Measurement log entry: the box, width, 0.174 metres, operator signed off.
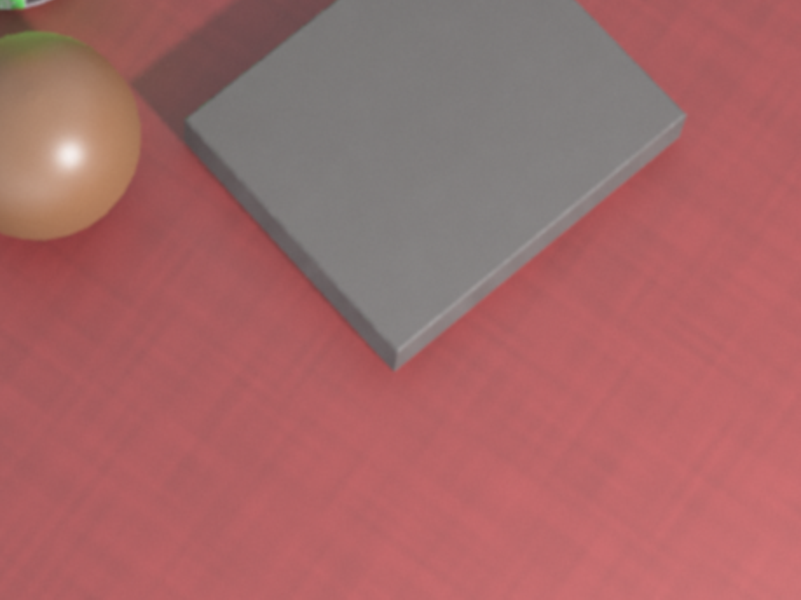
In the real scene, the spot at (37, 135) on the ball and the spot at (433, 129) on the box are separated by 0.183 metres, point to point.
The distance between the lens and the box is 1.482 metres.
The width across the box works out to 0.174 metres.
